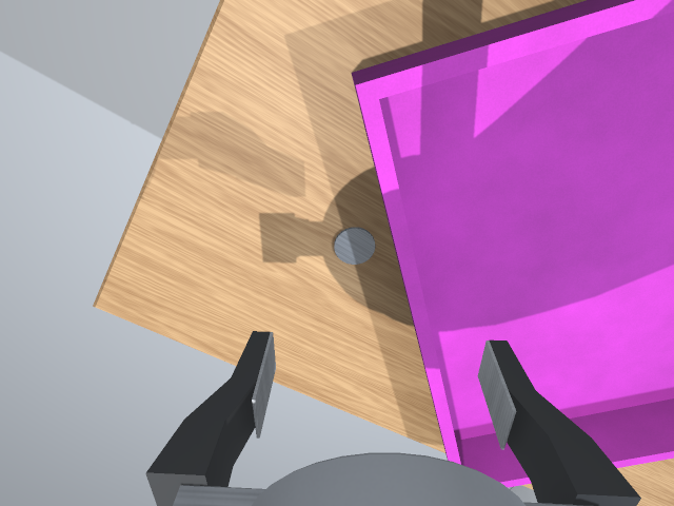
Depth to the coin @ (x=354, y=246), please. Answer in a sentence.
The depth of the coin @ (x=354, y=246) is 235 millimeters.
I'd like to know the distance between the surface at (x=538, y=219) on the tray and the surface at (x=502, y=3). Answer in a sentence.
From the surface at (x=538, y=219) on the tray to the surface at (x=502, y=3) it is 106 millimeters.
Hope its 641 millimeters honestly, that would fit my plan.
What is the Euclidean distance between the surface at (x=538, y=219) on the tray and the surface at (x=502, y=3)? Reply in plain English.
Straight-line distance, the surface at (x=538, y=219) on the tray to the surface at (x=502, y=3): 106 millimeters.
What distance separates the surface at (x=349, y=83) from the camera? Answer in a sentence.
The camera depth at the surface at (x=349, y=83) is 196 millimeters.
